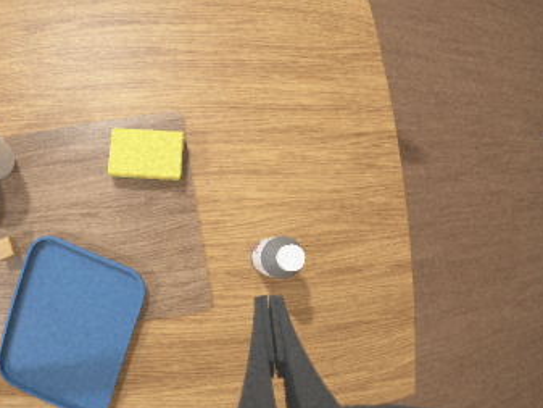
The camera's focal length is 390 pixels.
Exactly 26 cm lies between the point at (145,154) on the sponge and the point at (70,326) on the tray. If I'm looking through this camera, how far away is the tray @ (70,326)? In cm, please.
45.8

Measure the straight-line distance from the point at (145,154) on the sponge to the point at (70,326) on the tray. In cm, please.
26

